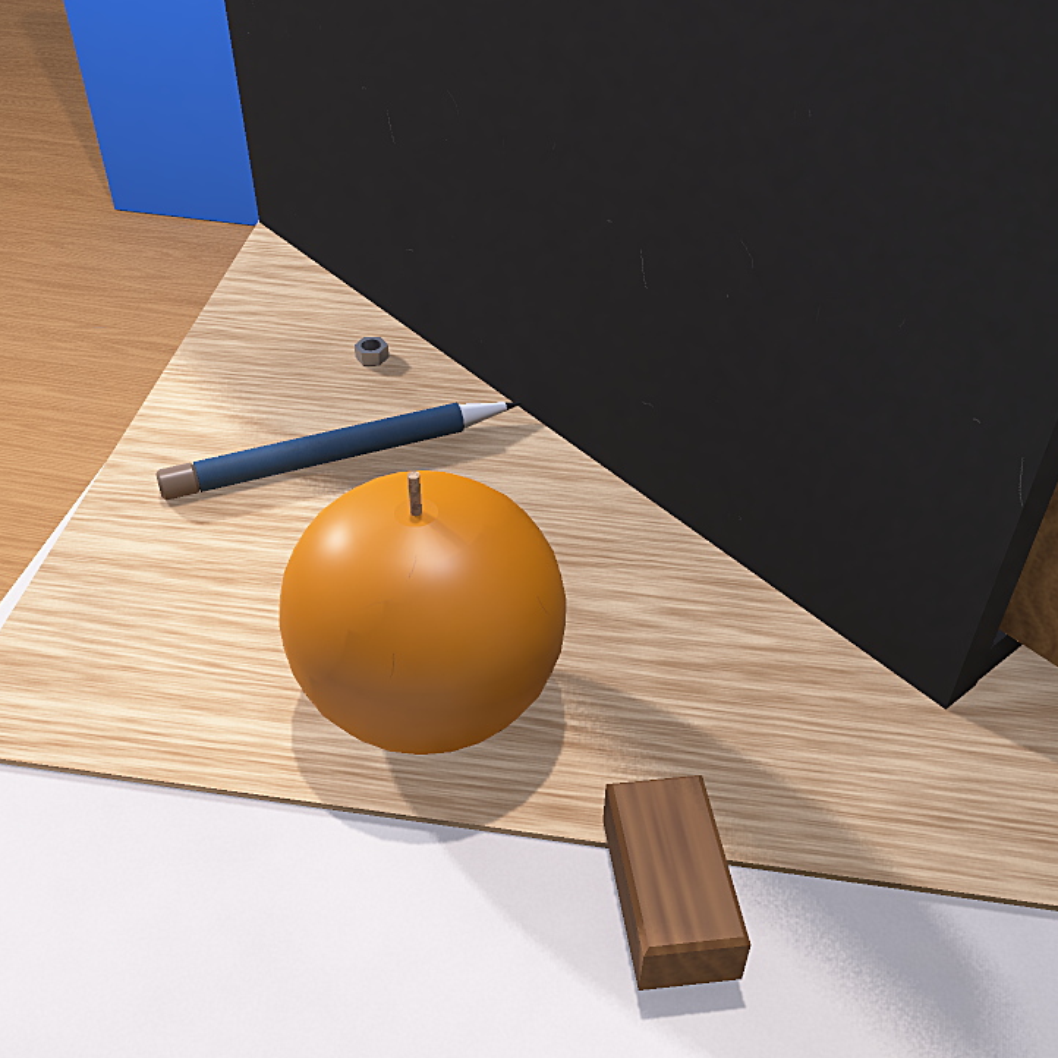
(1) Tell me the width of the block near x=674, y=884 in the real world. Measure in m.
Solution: approximately 0.022 m
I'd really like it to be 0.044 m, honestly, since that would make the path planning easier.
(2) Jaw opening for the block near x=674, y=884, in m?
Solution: approximately 0.022 m
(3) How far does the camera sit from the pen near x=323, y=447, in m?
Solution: approximately 0.357 m
